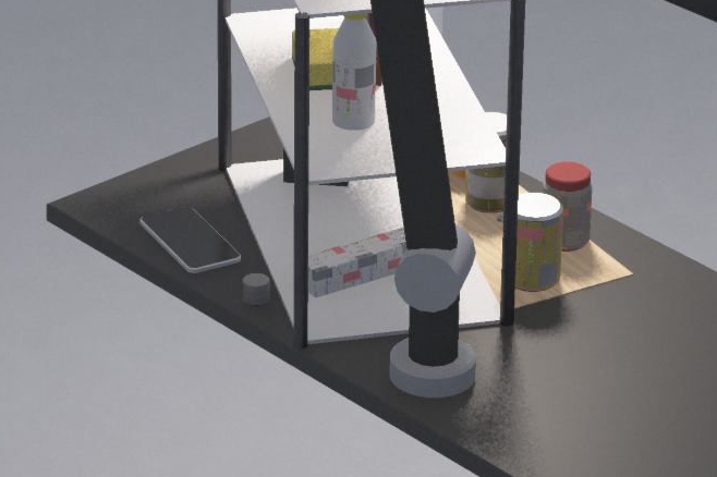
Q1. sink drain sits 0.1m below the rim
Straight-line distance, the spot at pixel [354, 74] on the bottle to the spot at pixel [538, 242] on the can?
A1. 0.34m

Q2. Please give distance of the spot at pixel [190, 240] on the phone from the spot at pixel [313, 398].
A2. 1.16m

